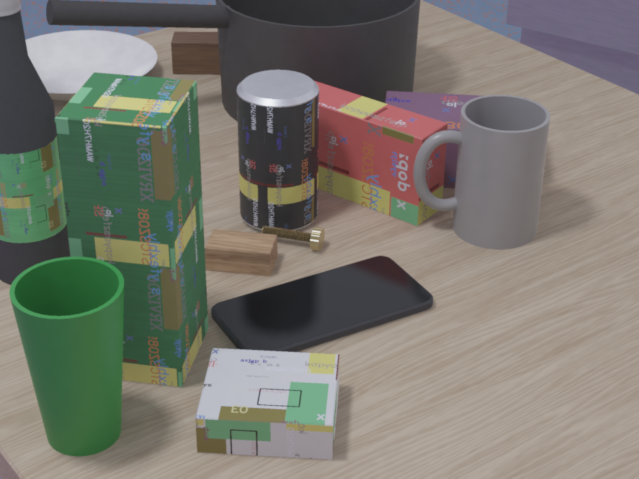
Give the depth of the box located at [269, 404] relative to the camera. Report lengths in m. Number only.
0.768
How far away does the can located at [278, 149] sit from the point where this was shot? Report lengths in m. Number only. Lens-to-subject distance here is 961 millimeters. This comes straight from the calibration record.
0.961
